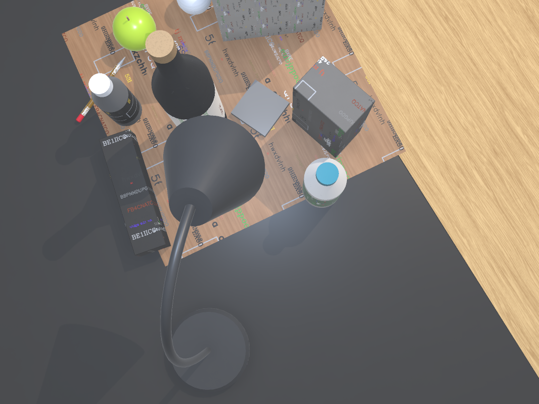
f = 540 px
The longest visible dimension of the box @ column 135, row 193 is 8 inches.
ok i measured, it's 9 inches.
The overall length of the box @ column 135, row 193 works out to 9 inches.
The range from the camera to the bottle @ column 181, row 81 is 30 inches.
